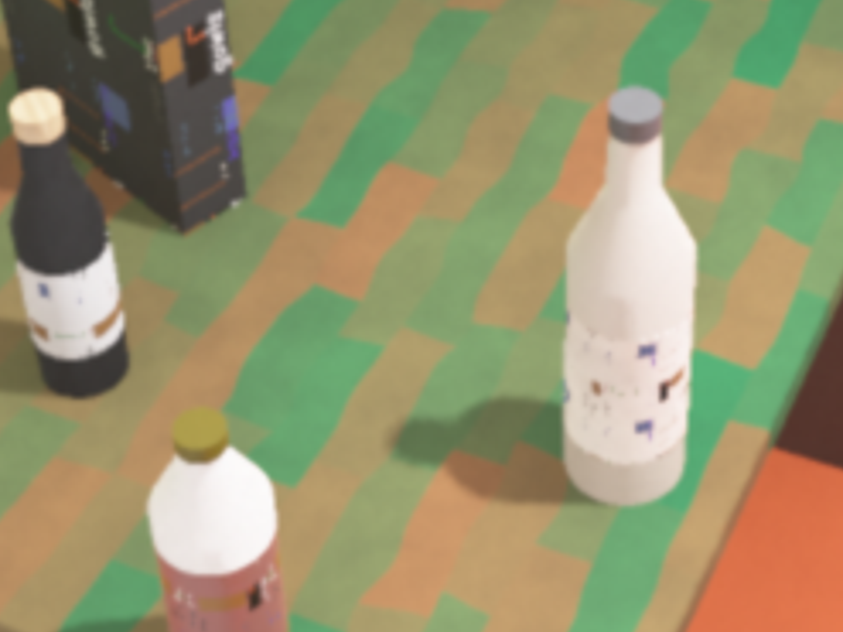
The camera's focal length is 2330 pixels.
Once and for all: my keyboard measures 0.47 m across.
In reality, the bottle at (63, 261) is 0.06 m wide.
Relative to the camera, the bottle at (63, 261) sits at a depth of 1.46 m.
